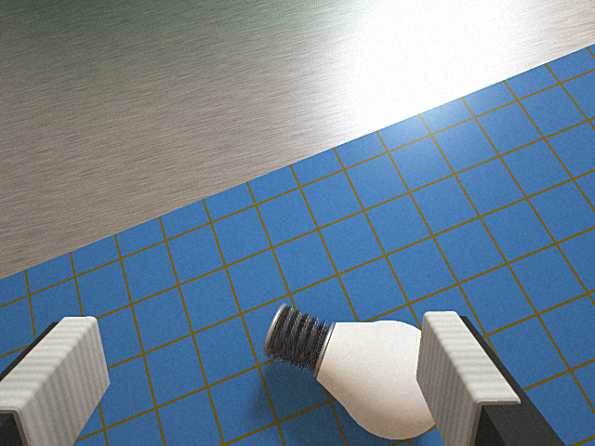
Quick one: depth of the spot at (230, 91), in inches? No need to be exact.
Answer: About 10 inches
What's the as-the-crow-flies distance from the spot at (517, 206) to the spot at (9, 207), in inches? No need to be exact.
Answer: About 12 inches
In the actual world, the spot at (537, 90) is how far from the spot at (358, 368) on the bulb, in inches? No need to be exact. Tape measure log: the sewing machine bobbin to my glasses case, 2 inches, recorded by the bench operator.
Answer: About 8 inches
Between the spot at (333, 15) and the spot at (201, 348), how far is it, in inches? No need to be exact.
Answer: About 9 inches
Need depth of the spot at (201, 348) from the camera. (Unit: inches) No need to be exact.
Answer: About 8 inches
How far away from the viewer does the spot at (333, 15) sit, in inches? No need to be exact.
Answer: About 10 inches
